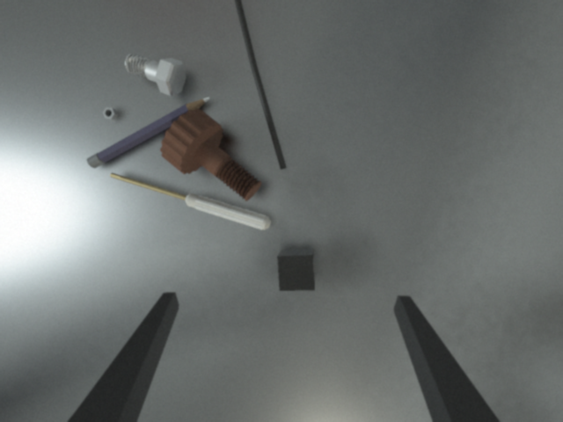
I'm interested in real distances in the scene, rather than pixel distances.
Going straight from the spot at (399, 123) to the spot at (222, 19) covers 17 centimeters.
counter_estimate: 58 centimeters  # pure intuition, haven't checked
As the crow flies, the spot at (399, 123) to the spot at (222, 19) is 17 centimeters.
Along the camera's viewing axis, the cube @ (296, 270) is 22.1 centimeters out.
